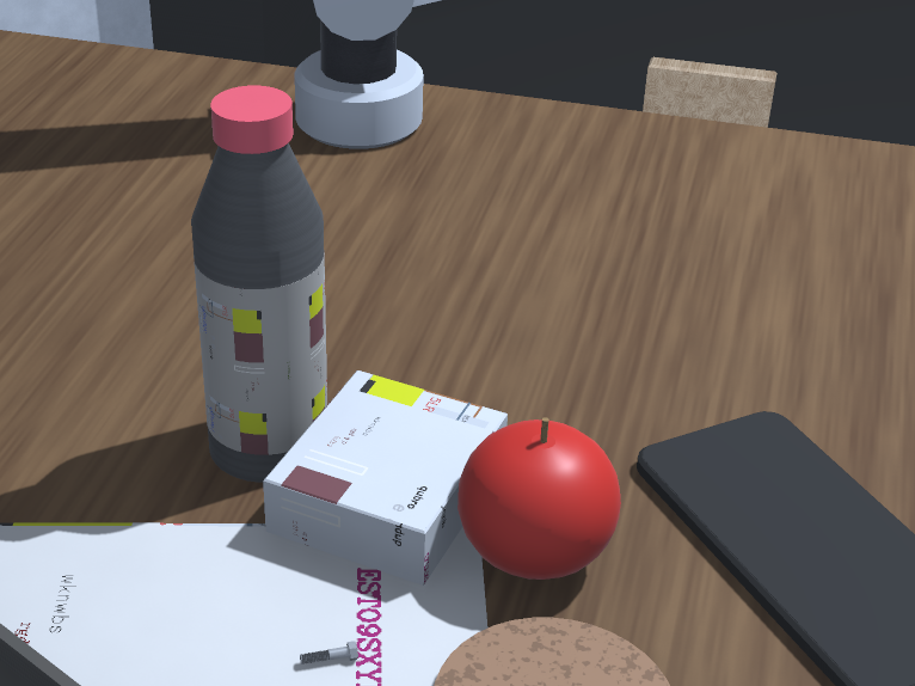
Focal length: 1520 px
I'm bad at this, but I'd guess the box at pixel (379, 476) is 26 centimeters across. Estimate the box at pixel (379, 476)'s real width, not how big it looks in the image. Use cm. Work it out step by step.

Depth ~ 59.6 cm
Edges: (297, 441), (458, 497)
Size in the image = sqrt((458 - 297)**2 + (497 - 441)**2) = 170 px
Actual size = depth * size in the image / focal length = 59.6 * 170 / 1520 = 6.7 cm
